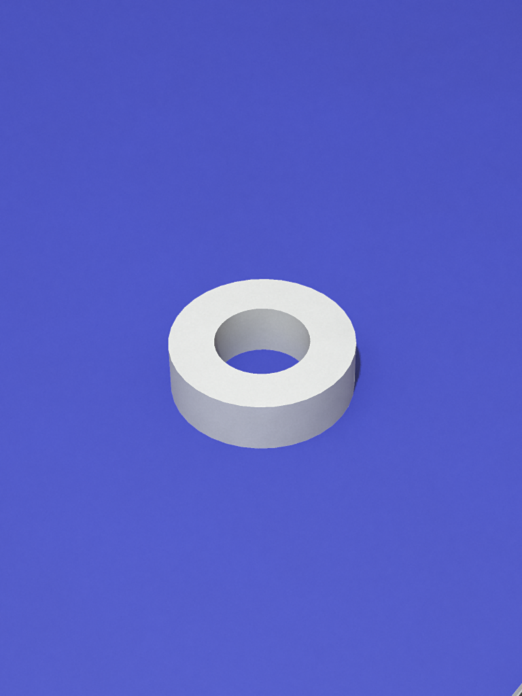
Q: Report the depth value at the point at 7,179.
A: 65.2 centimetres
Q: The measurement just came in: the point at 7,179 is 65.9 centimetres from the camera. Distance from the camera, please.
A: 65.9 centimetres
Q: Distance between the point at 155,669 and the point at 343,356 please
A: 12.7 centimetres
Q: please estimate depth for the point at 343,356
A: 55.5 centimetres
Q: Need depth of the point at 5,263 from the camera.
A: 62.2 centimetres
